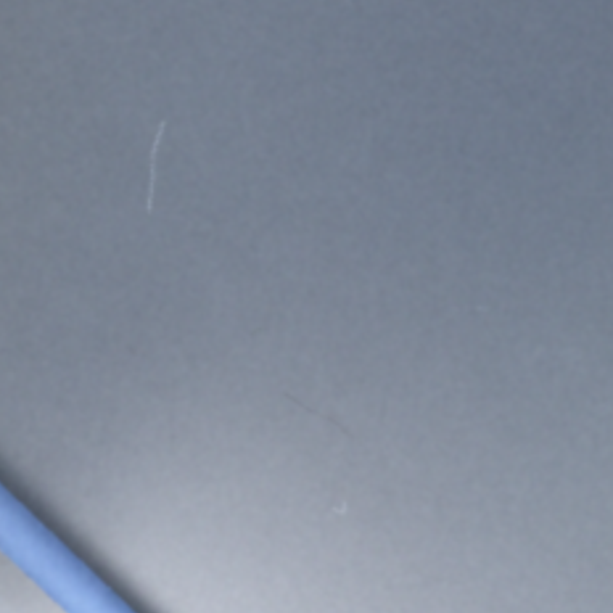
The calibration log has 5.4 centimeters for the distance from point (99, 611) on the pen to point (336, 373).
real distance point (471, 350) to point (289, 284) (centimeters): 3.1
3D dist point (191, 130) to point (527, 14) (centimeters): 5.5
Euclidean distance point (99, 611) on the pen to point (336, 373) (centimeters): 5.4
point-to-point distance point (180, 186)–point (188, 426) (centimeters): 3.8
